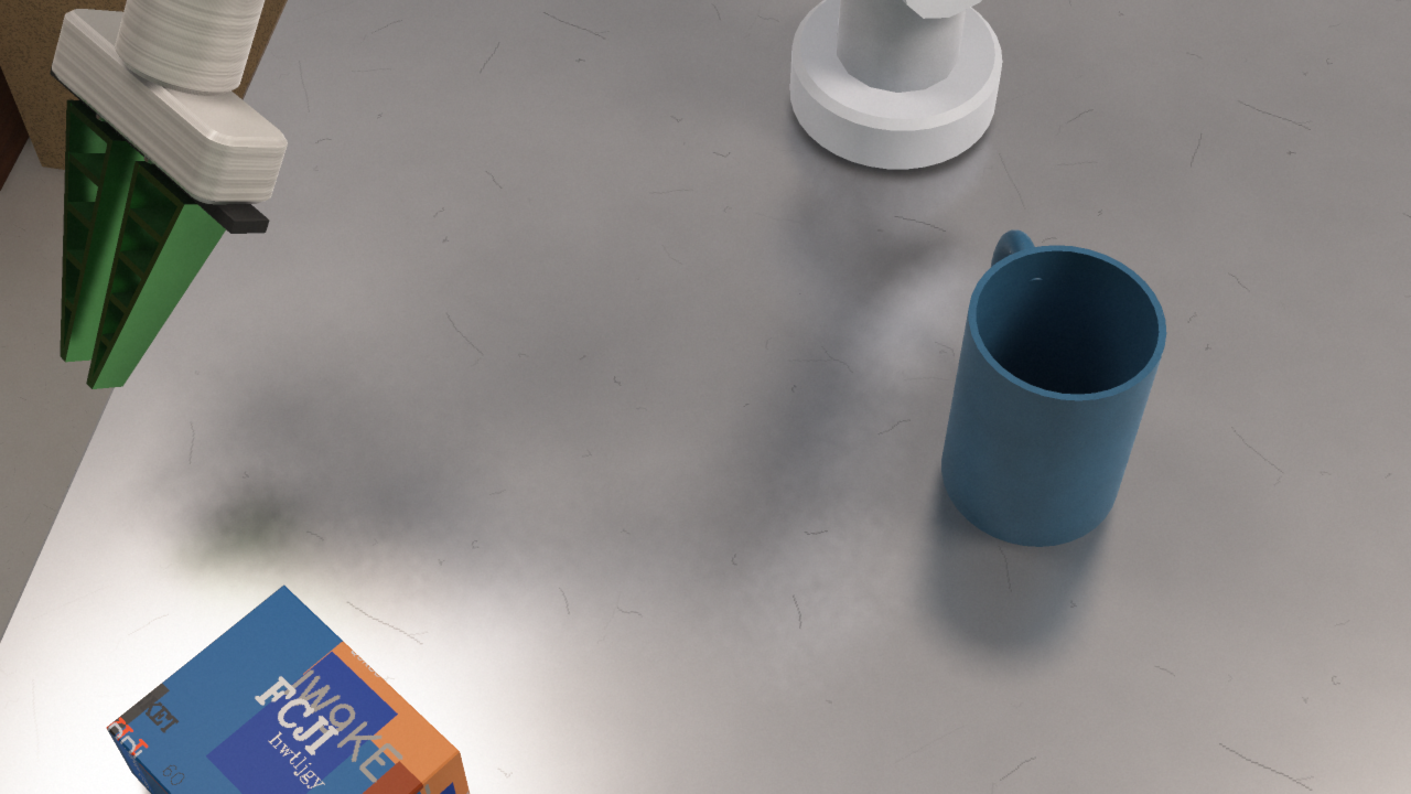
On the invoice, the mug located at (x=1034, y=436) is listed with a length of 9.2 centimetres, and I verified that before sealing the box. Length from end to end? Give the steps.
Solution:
Real size = 9.2 cm (from the question)
Answer: 9.2 cm
